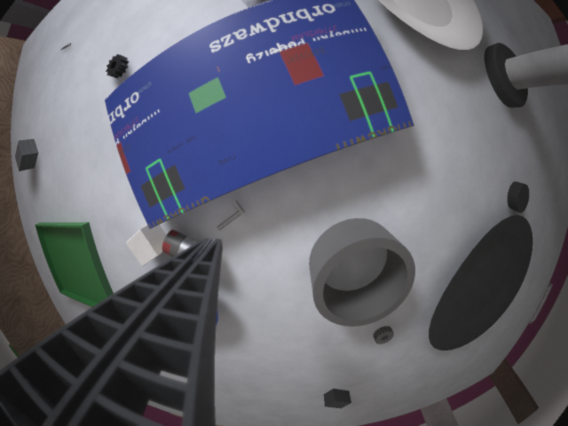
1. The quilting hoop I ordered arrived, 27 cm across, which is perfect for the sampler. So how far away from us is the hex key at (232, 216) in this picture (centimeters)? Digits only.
19.4
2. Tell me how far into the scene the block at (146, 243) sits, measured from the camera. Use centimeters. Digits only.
17.7
